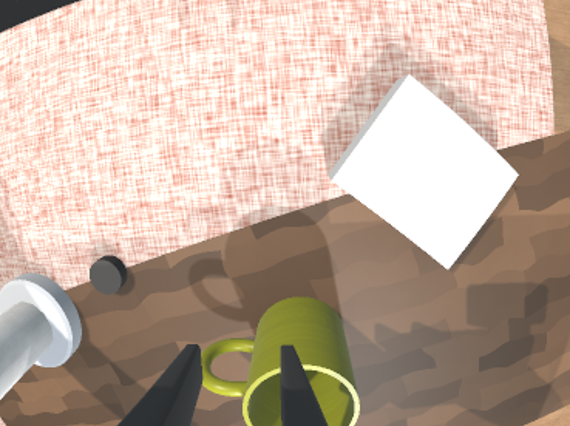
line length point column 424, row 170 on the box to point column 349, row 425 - 16.4 centimetres.
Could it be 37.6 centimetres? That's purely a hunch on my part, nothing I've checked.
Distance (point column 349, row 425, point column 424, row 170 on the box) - 16.4 centimetres.
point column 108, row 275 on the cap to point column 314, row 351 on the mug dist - 16.9 centimetres.
